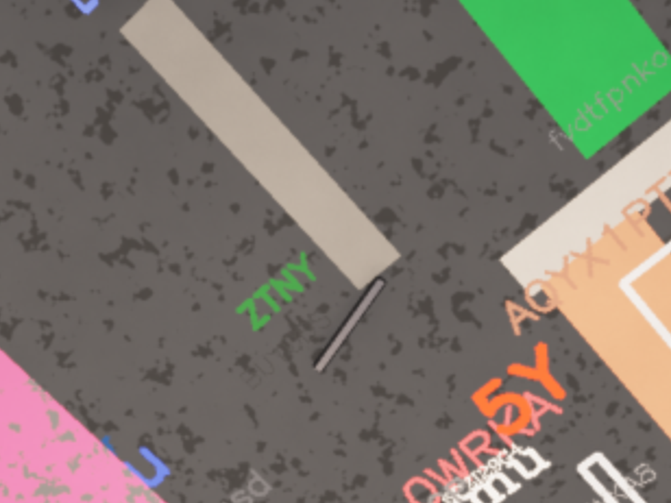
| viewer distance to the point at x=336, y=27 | 9.2 inches |
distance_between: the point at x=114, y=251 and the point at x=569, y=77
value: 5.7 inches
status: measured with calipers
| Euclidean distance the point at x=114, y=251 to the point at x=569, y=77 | 5.7 inches |
